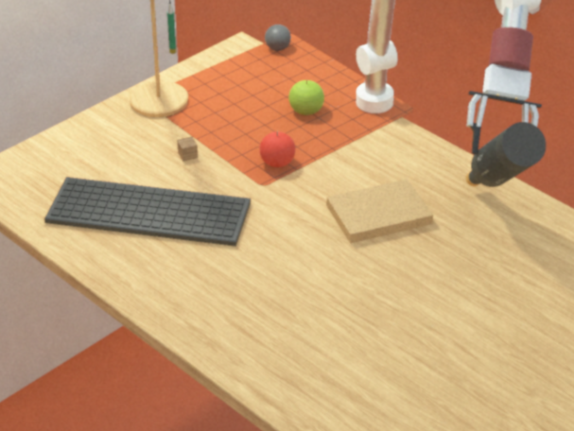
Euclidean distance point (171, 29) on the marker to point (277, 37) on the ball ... 0.44 m.
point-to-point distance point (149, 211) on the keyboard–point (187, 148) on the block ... 0.19 m.
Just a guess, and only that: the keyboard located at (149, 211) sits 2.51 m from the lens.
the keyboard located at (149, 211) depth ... 2.55 m.
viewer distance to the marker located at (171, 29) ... 2.58 m.
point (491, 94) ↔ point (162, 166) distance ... 0.65 m.
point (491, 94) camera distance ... 2.47 m.
